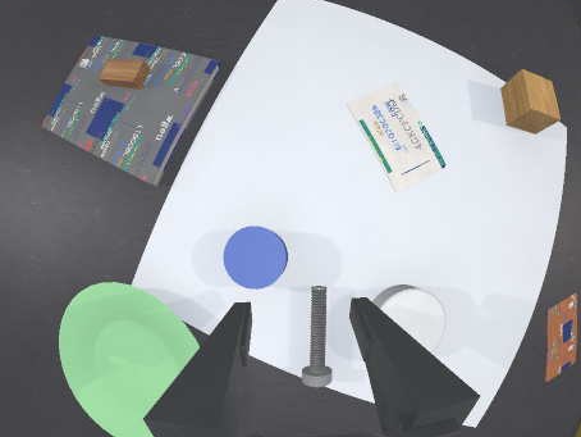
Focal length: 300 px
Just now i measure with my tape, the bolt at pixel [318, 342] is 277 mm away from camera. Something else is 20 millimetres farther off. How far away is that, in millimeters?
297
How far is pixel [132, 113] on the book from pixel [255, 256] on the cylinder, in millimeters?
238
